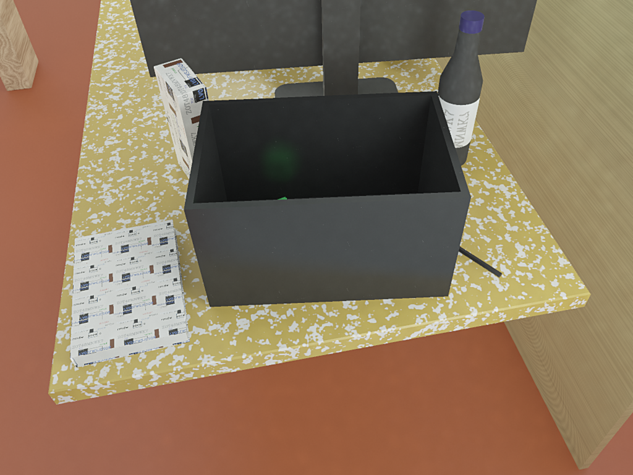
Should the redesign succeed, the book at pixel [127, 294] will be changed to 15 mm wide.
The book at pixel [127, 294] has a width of 133 mm.
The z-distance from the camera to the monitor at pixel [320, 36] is 900 mm.
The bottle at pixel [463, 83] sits 790 mm from the camera.
